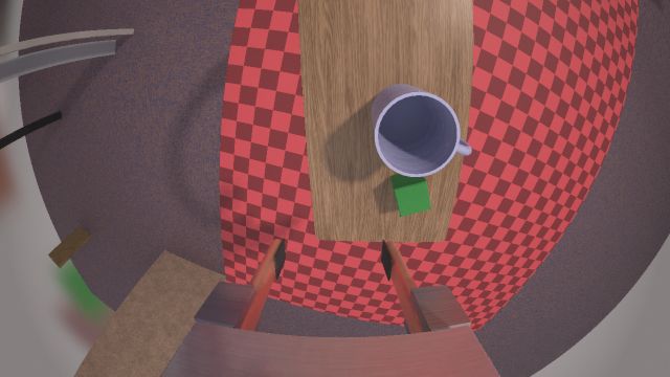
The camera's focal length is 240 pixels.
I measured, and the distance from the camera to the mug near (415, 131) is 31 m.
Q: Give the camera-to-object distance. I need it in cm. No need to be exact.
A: Roughly 31 cm. The 31 m figure must have the wrong number or unit.
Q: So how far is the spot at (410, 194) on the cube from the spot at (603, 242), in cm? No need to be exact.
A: 229 cm
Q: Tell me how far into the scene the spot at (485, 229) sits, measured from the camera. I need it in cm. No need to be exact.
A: 37 cm
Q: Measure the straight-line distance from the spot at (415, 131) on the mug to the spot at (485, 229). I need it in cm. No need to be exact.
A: 23 cm
